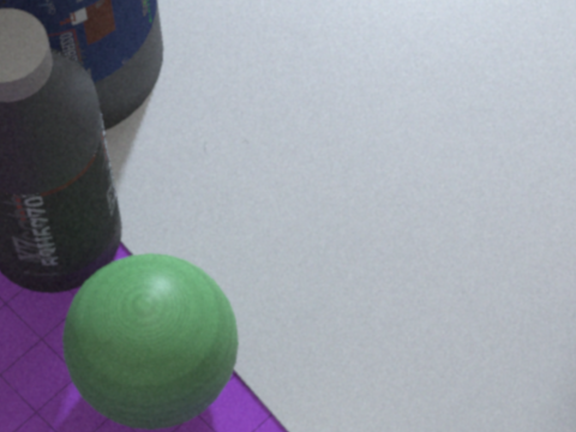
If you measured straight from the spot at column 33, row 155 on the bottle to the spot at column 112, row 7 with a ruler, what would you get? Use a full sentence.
In the real scene, the spot at column 33, row 155 on the bottle and the spot at column 112, row 7 are separated by 8.5 centimetres, point to point.
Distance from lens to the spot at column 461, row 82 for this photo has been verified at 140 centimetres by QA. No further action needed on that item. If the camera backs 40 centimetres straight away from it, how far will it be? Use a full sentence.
That would be 180 centimetres.
